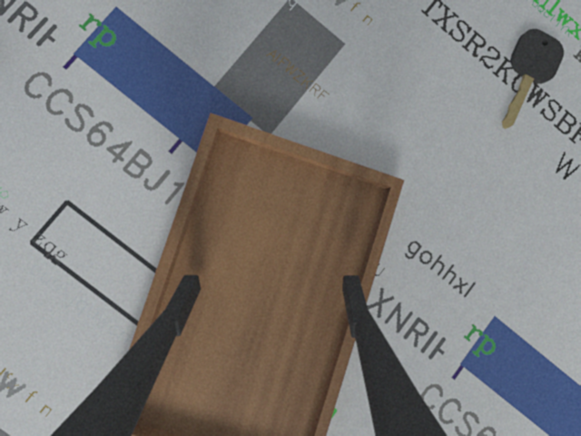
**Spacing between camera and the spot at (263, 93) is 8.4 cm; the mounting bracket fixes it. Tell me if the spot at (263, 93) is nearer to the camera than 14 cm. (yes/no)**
yes

